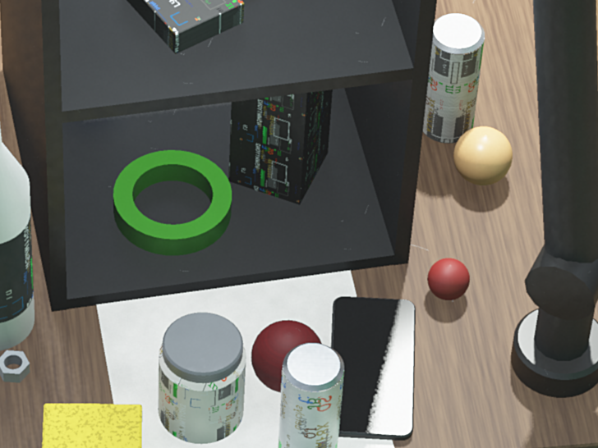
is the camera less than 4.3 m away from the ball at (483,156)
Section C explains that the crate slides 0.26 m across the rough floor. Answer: yes
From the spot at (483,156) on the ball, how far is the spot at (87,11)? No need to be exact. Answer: around 0.4 m
